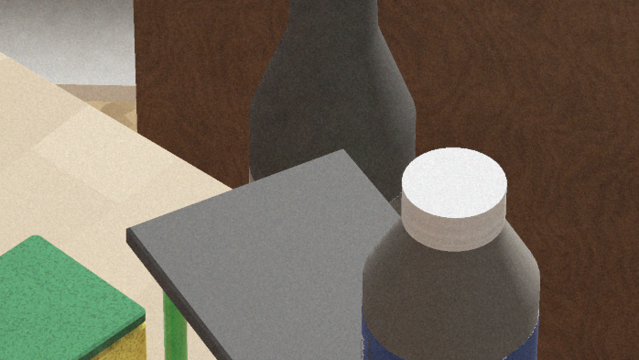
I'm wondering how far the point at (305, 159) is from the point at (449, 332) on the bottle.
They're about 0.31 m apart.

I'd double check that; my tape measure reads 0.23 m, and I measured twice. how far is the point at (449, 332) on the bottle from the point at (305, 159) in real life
You said it's 0.23 m.

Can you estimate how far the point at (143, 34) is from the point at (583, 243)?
I get 0.19 m.

